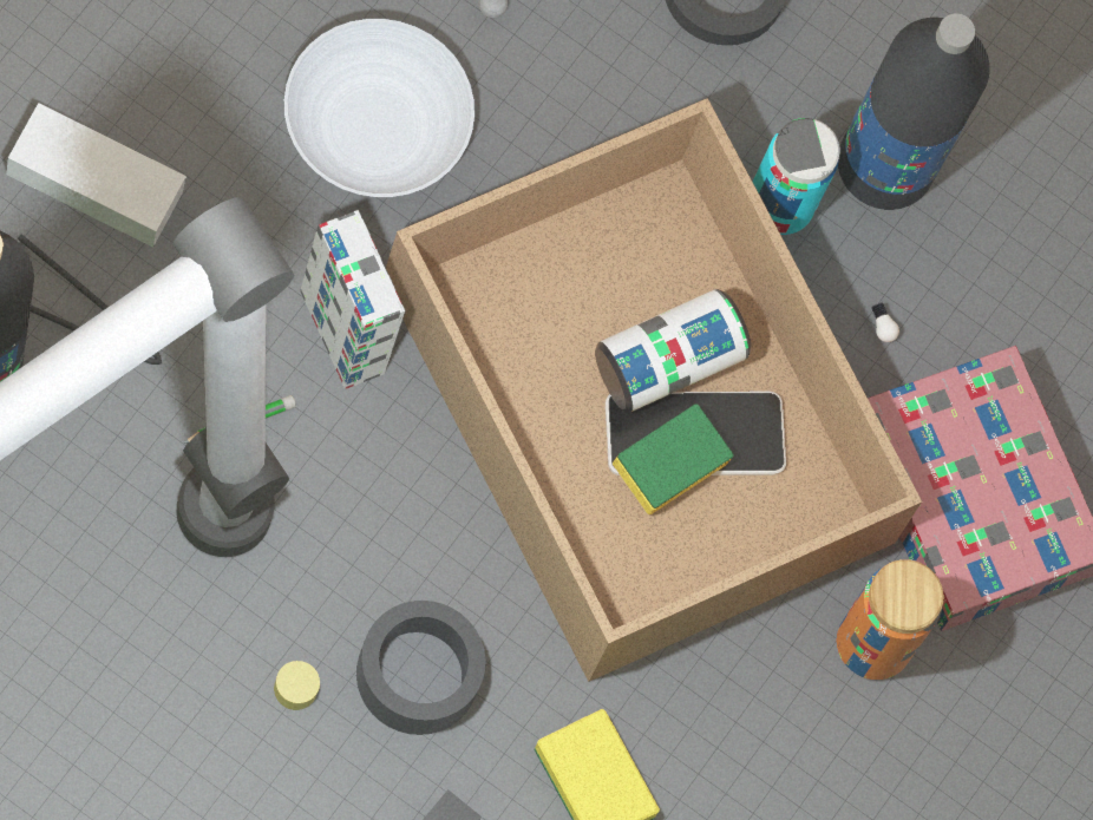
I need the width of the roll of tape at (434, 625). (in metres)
~0.1 m
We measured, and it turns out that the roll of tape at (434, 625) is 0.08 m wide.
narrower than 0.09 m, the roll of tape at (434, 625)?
yes
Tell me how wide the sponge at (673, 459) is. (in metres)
~0.04 m
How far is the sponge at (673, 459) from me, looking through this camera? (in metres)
~3.73 m
